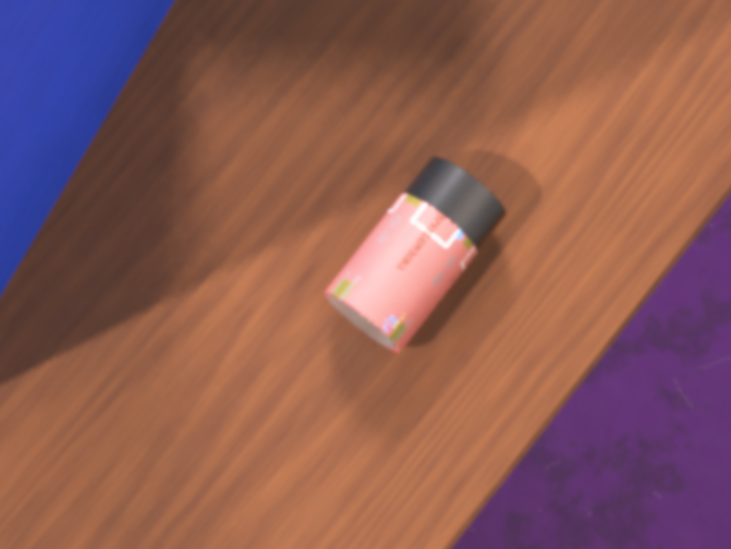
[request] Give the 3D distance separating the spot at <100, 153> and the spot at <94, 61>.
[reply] approximately 0.069 metres
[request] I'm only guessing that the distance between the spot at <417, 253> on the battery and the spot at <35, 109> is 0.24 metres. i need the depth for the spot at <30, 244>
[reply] approximately 0.791 metres
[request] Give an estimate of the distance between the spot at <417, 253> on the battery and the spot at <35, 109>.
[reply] approximately 0.146 metres
